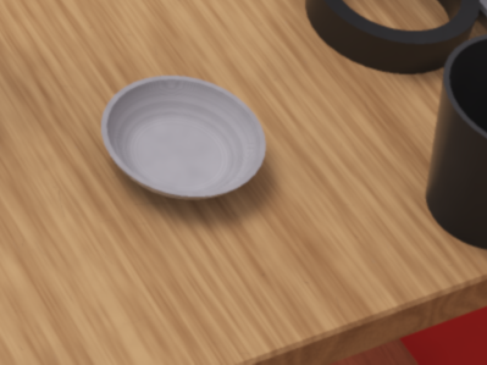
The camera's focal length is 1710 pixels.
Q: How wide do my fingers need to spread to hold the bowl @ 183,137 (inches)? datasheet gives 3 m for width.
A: That 3 m doesn't fit this picture. I'd estimate 3 in.
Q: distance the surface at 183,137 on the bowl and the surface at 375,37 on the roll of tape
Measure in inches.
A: 5 in.
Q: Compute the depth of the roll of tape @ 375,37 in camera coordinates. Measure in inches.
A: 37 in.
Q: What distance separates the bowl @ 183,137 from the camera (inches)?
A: 35 in.
